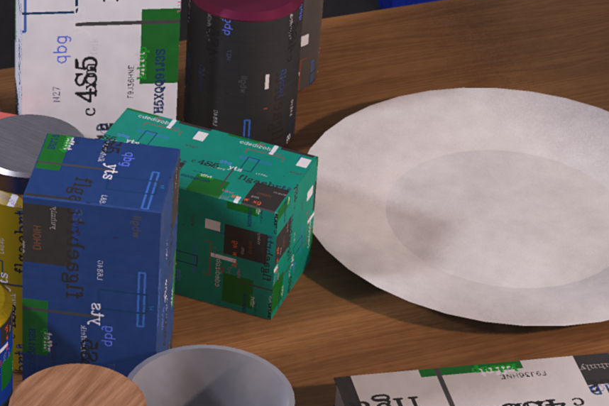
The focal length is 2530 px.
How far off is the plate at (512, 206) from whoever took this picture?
approximately 1.61 meters
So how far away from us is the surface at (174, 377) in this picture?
approximately 1.31 meters
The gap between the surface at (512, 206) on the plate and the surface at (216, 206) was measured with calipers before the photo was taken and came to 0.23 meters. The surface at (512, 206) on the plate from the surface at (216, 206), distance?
0.23 meters
